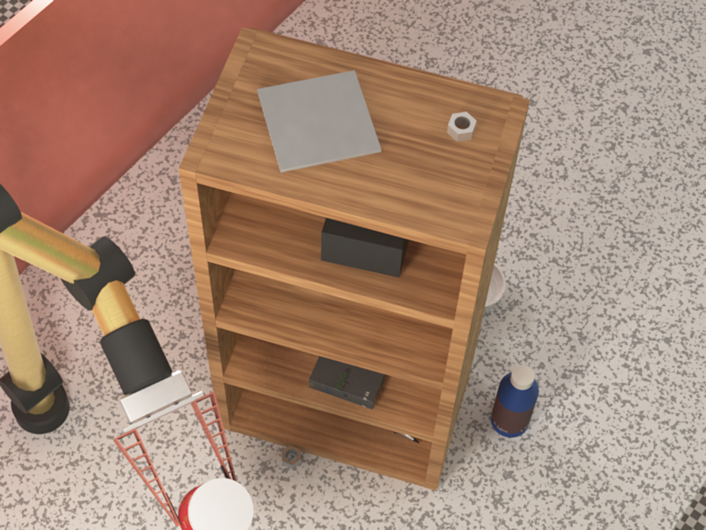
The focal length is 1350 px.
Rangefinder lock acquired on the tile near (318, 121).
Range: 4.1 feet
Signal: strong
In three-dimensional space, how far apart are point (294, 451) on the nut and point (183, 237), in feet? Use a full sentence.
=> Measured in 3D, the distance from point (294, 451) on the nut to point (183, 237) is 1.2 feet.
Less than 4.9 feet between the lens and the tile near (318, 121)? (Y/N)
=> Y
